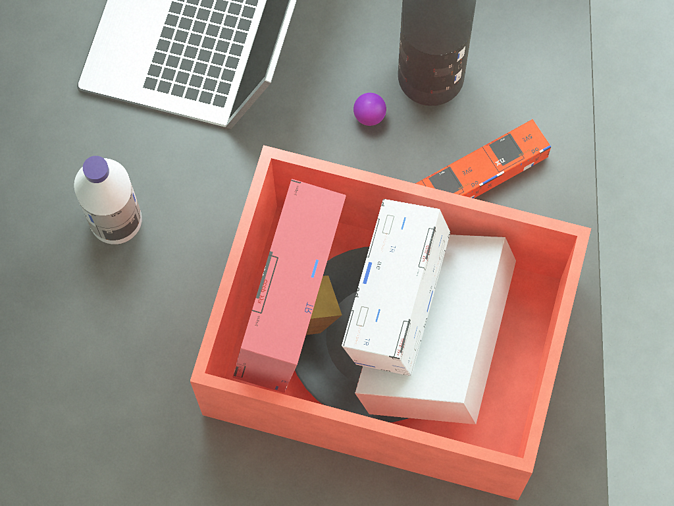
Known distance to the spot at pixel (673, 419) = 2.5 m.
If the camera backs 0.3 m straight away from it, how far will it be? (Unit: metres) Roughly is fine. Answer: 2.8
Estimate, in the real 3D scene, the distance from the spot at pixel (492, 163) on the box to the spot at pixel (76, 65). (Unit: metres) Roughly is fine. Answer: 0.5
